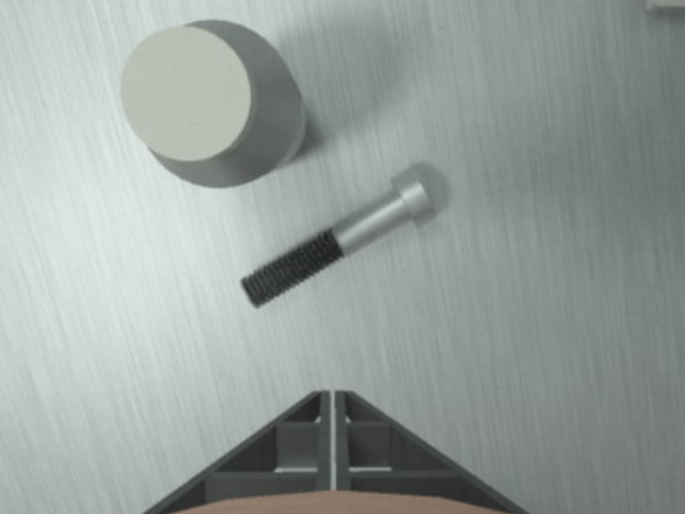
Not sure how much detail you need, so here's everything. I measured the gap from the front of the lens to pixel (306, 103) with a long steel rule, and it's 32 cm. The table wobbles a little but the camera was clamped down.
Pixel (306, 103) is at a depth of 32 cm.
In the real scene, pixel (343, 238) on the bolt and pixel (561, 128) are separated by 13.4 cm, point to point.
